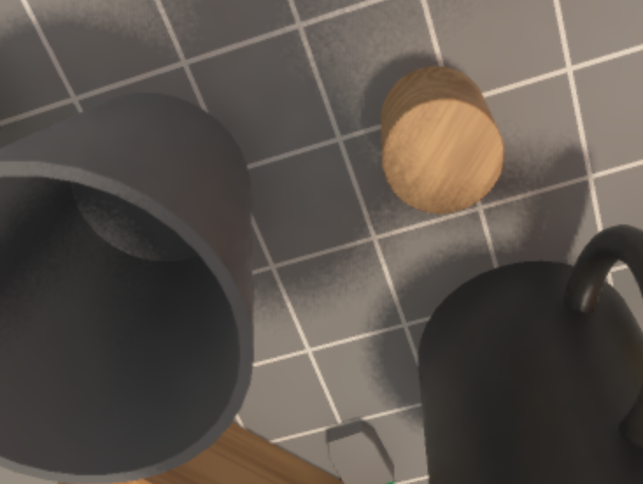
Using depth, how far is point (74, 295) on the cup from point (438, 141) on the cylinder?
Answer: 4.6 inches
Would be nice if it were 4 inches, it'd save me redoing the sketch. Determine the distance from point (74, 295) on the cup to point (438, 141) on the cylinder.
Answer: 4.6 inches
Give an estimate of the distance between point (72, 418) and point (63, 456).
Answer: 0.5 inches
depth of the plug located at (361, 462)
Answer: 11.2 inches
